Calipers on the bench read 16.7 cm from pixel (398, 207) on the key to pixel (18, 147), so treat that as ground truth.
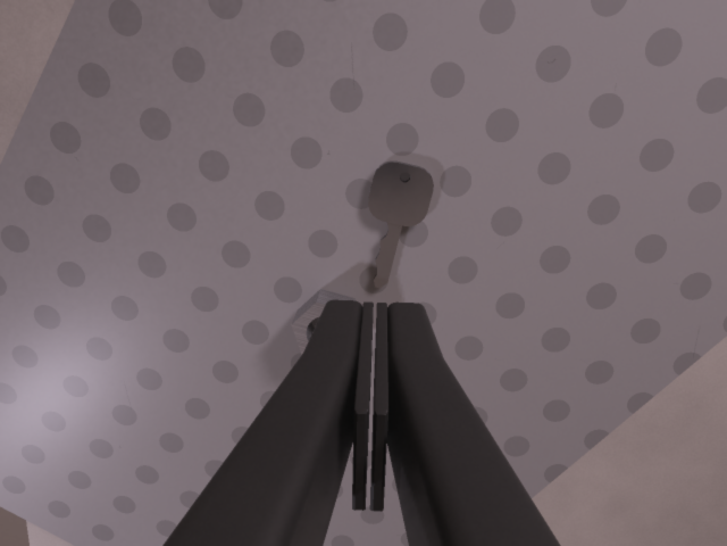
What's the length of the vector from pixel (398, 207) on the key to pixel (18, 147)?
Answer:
16.7 cm.
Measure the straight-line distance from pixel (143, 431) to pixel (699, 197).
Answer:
Around 29.2 cm.
